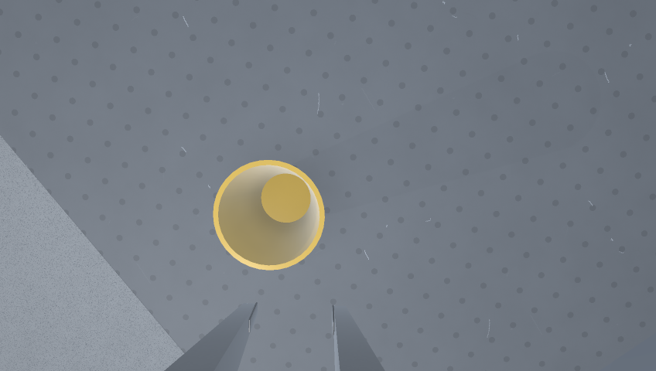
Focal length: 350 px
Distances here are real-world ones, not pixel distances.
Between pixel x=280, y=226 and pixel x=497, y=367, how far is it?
22.2 centimetres
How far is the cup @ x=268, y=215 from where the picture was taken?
28.7 centimetres
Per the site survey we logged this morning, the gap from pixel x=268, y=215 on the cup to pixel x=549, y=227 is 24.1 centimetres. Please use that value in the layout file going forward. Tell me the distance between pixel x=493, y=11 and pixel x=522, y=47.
3.8 centimetres
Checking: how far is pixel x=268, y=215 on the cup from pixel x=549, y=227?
24.1 centimetres
